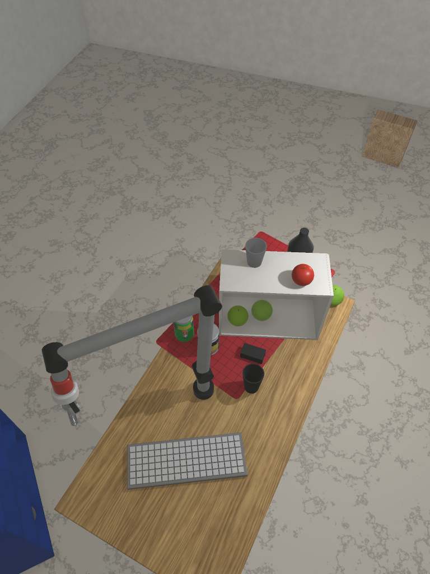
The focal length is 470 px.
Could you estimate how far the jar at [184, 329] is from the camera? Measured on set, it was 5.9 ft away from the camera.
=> 5.9 ft.
